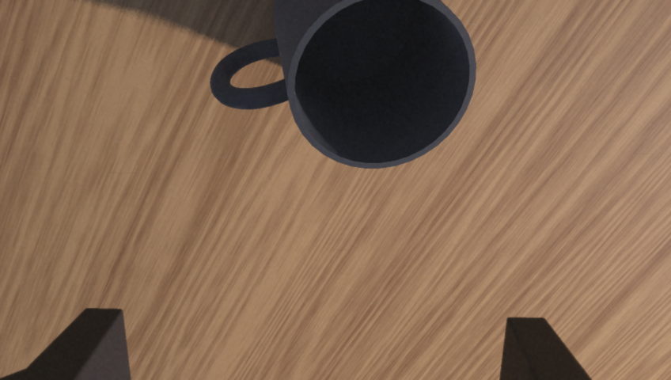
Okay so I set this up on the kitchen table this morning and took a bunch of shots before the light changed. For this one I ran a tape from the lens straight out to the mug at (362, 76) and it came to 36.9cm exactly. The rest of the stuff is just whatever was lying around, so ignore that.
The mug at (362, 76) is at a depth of 36.9cm.
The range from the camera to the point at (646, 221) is 47.2cm.
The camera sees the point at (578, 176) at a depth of 43.9cm.
